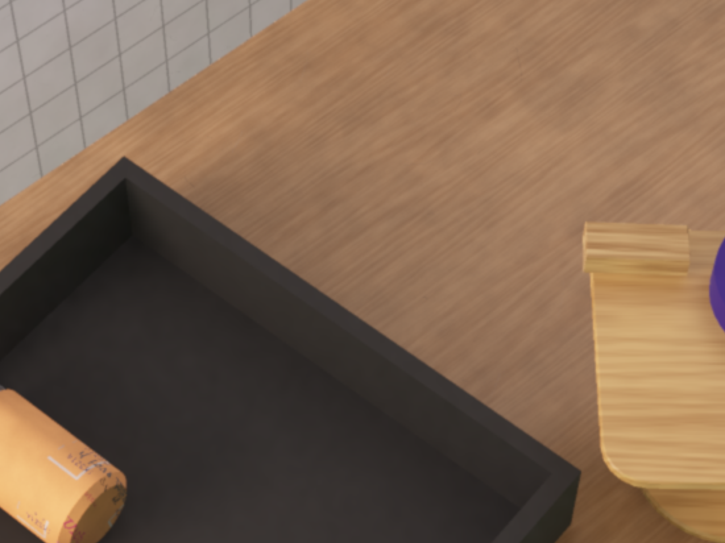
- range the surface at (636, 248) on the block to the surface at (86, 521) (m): 0.4
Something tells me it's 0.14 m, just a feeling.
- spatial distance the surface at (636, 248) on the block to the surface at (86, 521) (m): 0.4
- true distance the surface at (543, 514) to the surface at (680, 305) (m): 0.16
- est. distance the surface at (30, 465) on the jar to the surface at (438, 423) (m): 0.28
